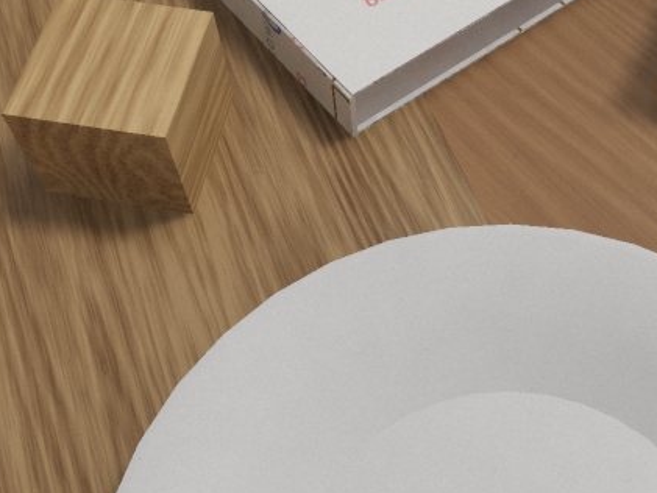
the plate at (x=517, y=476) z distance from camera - 233 millimetres
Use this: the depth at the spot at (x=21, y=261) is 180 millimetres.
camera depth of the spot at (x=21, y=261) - 180 millimetres
